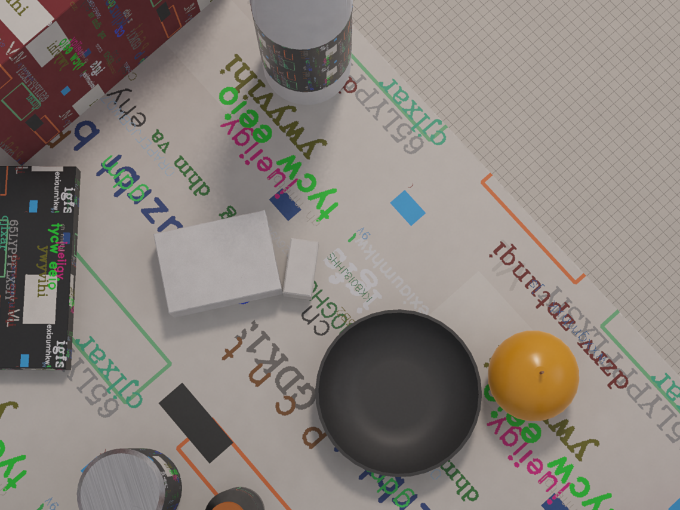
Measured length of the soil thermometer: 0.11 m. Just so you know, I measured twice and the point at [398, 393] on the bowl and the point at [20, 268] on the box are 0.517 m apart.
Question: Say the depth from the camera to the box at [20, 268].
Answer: 1.438 m

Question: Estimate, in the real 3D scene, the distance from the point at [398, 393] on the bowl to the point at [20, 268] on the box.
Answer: 0.517 m

